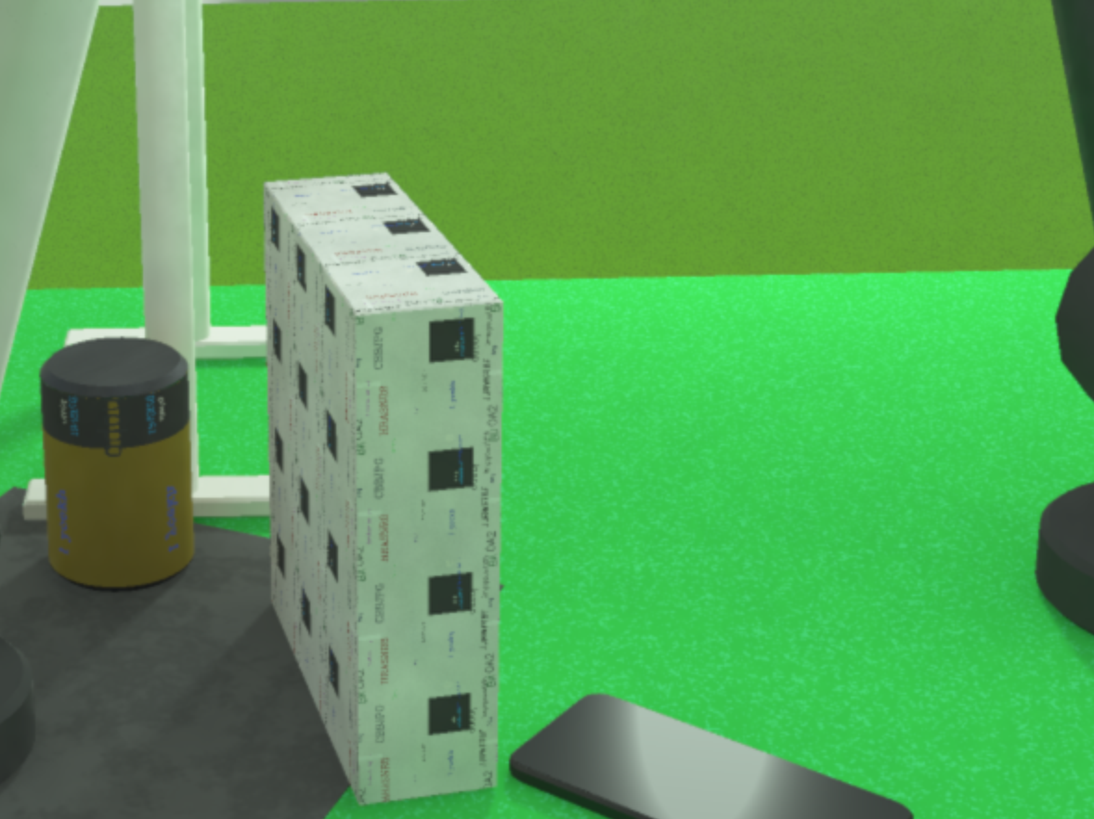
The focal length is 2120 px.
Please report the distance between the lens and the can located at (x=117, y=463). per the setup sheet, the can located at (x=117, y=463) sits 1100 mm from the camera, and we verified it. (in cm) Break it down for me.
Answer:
Depth ≈ 110.0 cm, as given
There's nothing to calculate: the depth is 110.0 cm.
